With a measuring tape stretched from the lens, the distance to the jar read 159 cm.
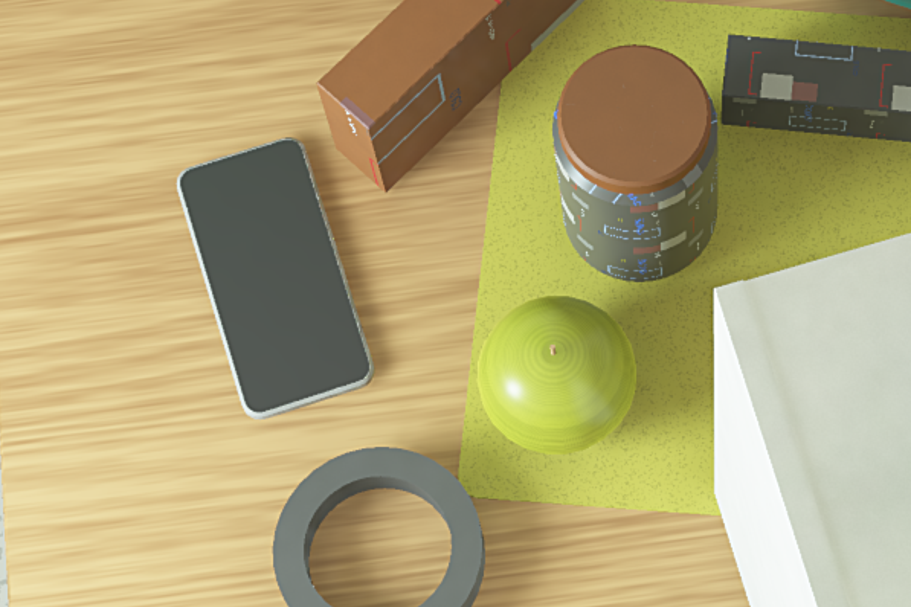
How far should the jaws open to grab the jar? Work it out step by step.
Distance ≈ 159.0 cm (from the question)
Opposite edges: (556, 163), (716, 163)
Size in the image = 716 − 556 = 160 px
Focal length ≈ 3150 px
Actual size = distance × size in the image / focal length = 159.0 × 160 / 3150 = 8.1 cm
